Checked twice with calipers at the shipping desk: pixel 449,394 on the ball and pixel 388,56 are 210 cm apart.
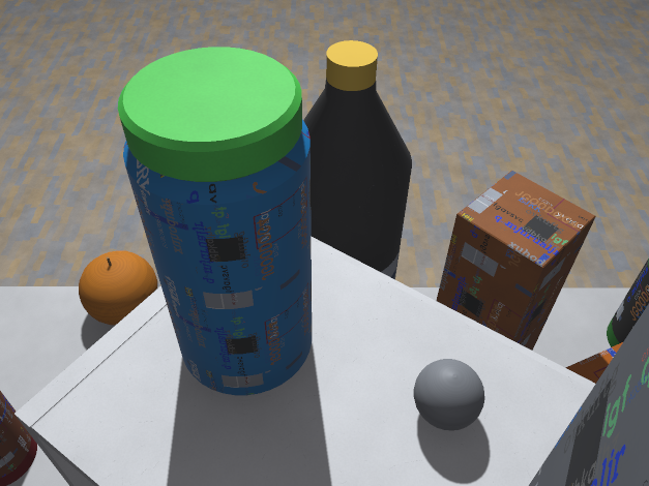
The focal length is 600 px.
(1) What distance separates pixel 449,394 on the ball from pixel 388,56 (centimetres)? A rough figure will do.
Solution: 210 cm
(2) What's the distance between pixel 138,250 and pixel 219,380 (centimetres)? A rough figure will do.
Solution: About 134 cm
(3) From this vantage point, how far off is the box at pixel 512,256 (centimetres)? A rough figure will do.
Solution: About 43 cm
